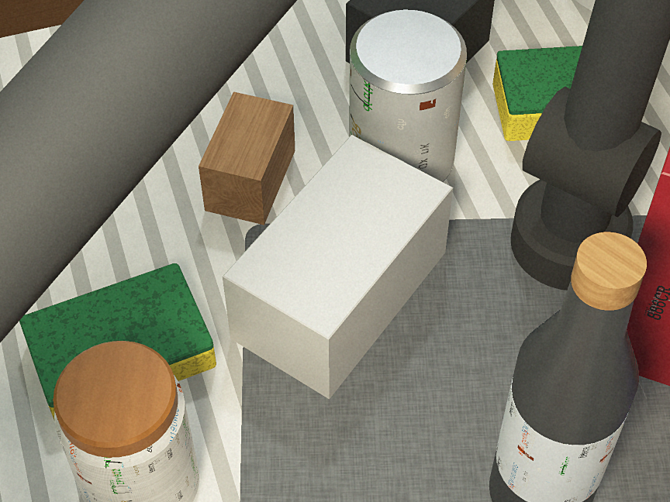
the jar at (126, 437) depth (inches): 24.3
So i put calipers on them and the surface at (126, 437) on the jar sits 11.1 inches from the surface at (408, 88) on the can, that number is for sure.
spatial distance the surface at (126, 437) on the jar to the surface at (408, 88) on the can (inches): 11.1
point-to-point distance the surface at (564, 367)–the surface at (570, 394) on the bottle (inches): 0.6
